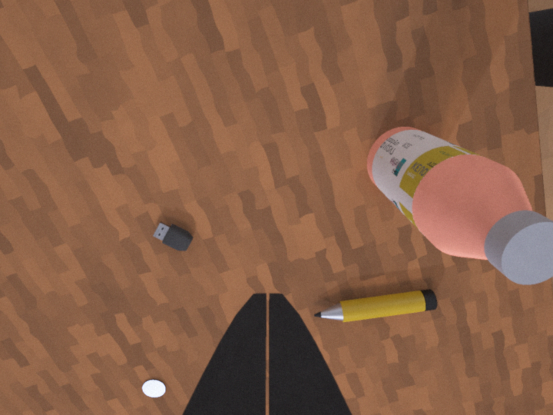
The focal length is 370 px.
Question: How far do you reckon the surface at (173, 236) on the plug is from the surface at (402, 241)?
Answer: Approx. 19.9 centimeters.

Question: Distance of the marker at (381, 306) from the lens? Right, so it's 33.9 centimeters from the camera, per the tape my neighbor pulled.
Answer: 33.9 centimeters.

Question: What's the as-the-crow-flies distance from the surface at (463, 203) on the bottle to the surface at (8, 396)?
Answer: Approx. 45.2 centimeters.

